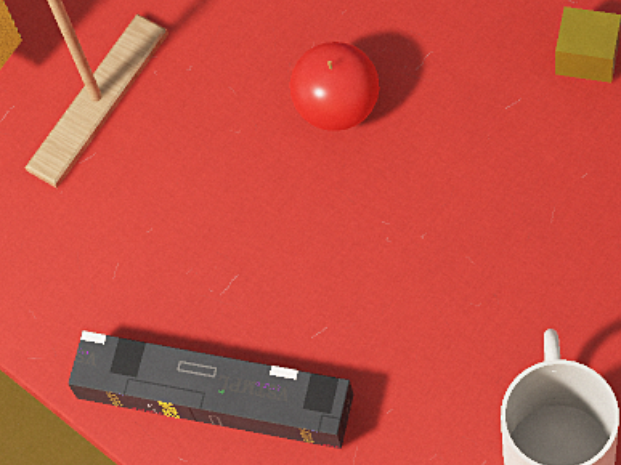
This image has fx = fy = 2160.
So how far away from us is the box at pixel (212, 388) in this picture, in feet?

about 5.3 feet

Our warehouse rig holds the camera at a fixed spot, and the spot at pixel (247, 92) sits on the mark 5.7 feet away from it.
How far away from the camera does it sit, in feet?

5.7 feet

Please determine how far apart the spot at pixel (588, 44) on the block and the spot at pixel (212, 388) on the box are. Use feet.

about 1.3 feet

